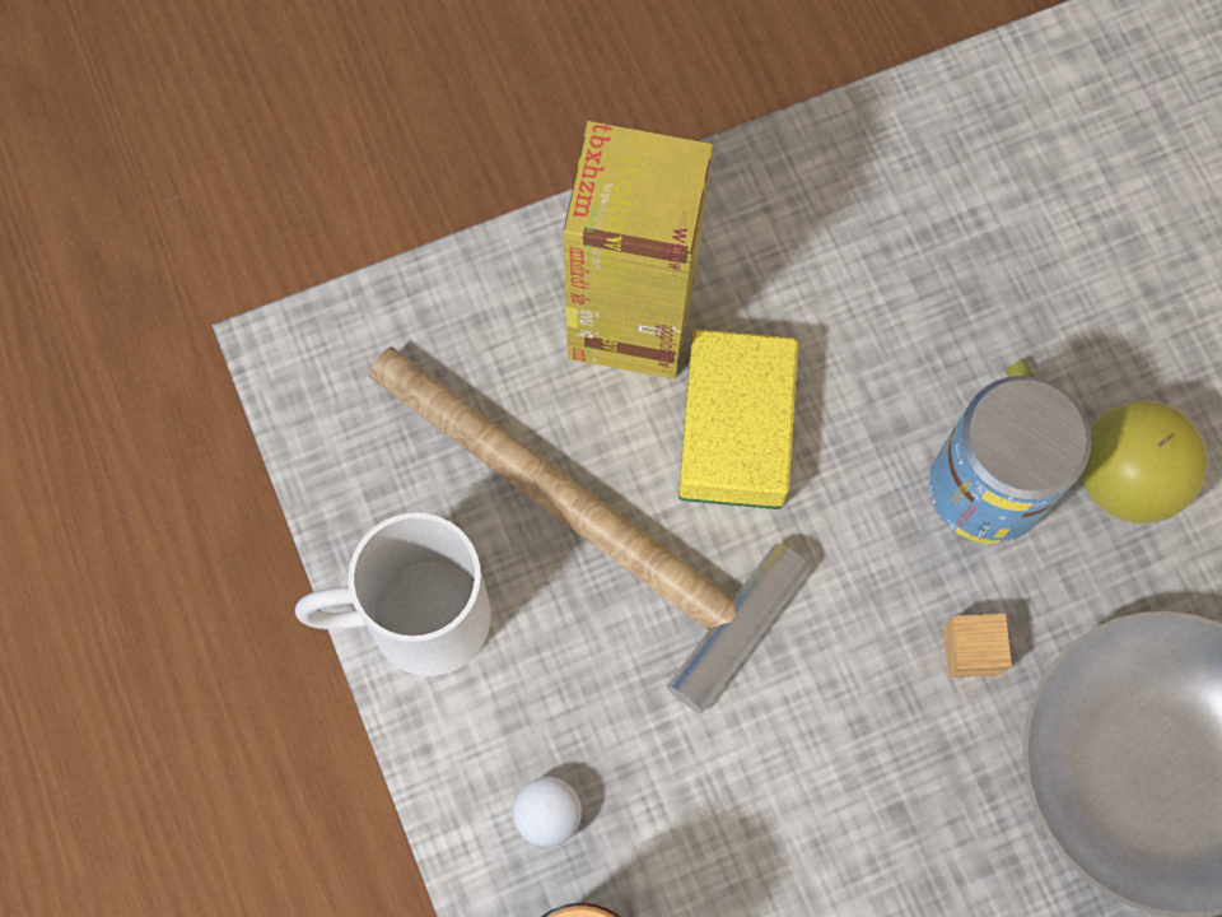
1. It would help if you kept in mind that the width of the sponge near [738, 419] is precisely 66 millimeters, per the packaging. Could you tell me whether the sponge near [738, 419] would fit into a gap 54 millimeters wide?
No.
